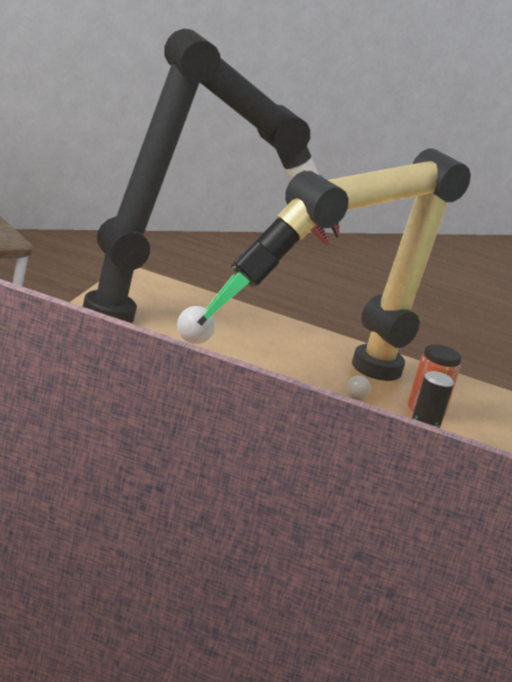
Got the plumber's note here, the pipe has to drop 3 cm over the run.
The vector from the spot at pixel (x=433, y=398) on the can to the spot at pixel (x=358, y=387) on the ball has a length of 20 cm.
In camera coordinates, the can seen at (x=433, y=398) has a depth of 268 cm.
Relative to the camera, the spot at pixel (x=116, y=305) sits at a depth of 291 cm.
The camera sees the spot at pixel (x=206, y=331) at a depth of 265 cm.
